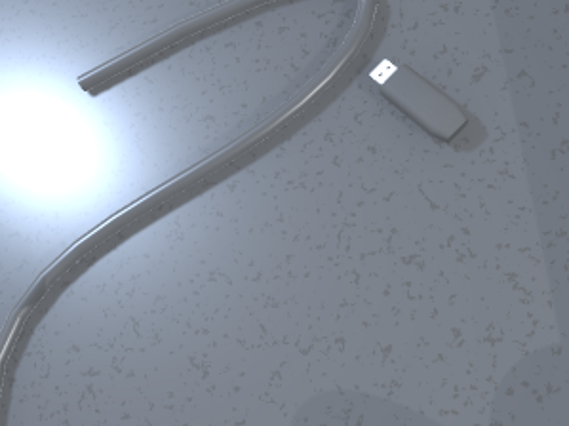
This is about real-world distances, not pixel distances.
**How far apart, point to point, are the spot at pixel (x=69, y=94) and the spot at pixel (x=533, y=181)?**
183 mm

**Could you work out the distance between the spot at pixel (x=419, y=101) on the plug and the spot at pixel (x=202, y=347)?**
114 mm

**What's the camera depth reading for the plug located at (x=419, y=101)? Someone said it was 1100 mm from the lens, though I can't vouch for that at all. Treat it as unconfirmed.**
233 mm

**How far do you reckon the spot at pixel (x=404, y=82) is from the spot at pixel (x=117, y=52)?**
121 mm

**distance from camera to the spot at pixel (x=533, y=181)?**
226 mm

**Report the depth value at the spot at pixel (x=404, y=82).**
236 mm

